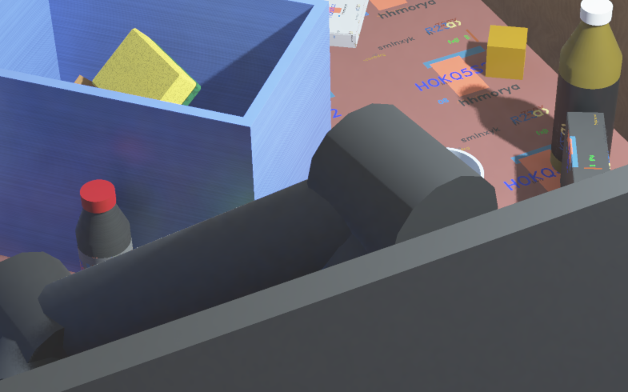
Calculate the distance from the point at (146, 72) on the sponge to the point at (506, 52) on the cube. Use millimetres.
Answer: 461 mm.
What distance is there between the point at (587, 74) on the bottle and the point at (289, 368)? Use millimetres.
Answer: 777 mm.
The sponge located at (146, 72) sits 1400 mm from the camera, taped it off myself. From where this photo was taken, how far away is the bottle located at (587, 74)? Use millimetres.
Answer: 1488 mm.
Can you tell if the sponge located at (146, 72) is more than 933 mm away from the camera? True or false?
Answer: True.
